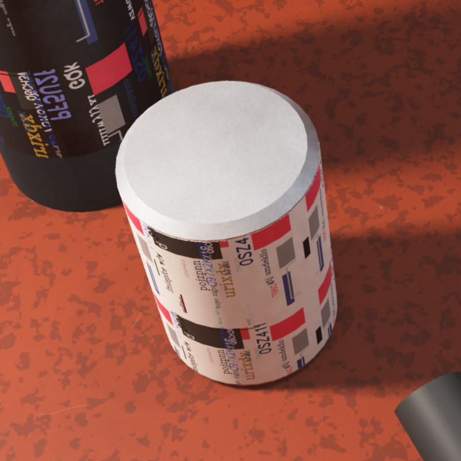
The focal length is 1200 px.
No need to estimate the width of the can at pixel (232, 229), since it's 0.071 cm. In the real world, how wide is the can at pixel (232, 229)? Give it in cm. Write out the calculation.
0.071 cm can't be right, so I'll go by the picture.
Distance from the camera: about 44.1 cm
Edges: (137, 244), (328, 222)
Apparent size = sqrt((328 - 137)^2 + (244 - 222)^2) = 192 px
True size = distance from the camera * apparent size / focal length = 44.1 * 192 / 1200 = 7.1 cm
